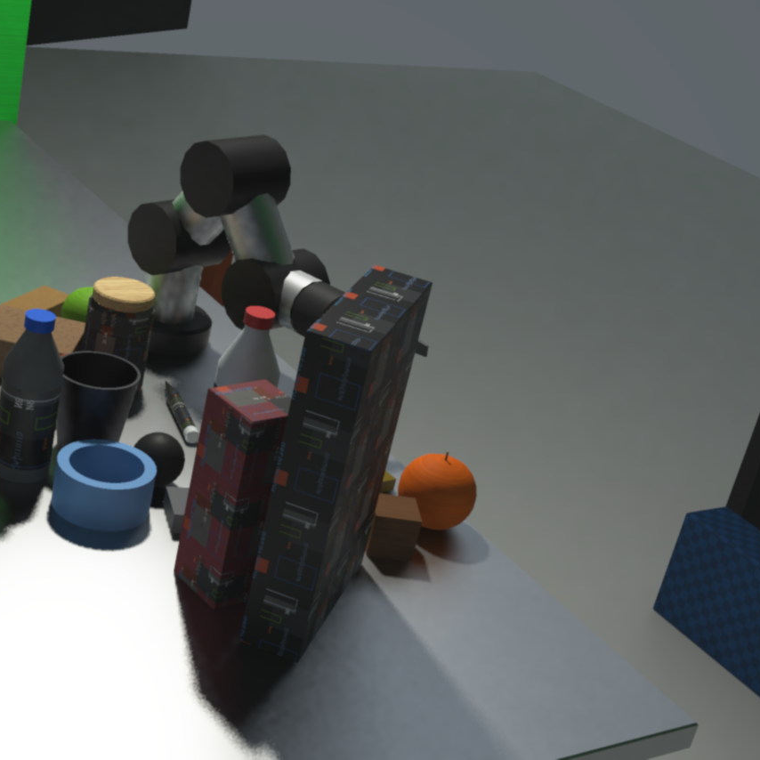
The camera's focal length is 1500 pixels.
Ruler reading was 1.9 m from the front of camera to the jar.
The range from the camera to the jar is 1.9 m.
